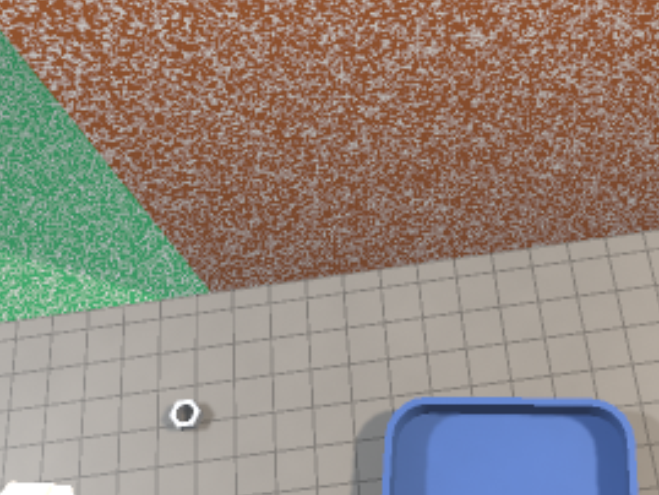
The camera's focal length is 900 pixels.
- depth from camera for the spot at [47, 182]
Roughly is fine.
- Around 61 inches.
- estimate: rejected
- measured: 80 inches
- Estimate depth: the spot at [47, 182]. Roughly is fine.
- 80 inches.
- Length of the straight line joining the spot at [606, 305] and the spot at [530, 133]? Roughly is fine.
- Around 30 inches.
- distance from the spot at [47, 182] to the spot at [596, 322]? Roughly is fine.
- Around 66 inches.
